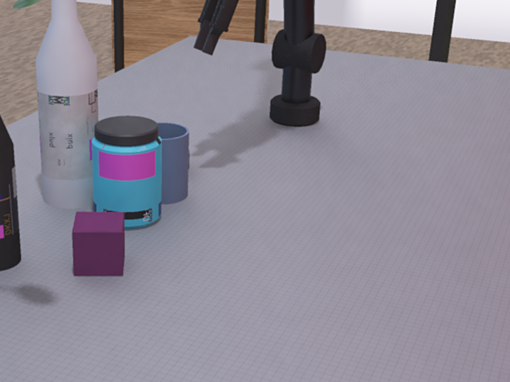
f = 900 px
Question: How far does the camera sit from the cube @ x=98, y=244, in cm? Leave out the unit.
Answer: 98.1

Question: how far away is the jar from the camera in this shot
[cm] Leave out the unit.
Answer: 107.2

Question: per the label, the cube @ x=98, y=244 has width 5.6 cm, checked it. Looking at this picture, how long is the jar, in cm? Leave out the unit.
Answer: 13.7

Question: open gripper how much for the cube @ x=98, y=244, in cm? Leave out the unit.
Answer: 5.6

